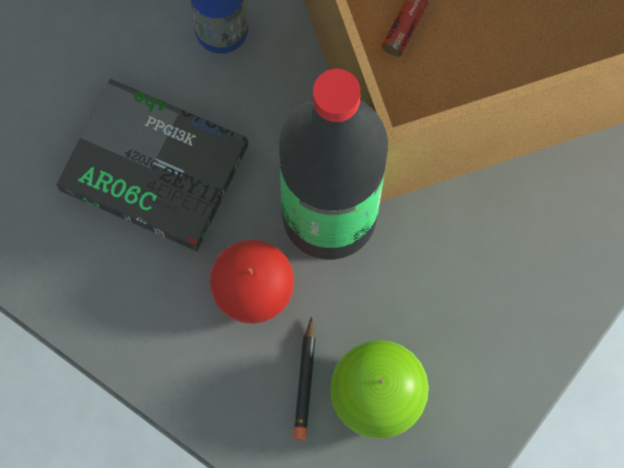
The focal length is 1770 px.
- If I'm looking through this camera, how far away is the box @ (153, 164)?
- approx. 1401 millimetres
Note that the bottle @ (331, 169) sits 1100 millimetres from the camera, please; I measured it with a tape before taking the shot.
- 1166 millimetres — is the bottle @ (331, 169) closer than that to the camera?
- yes
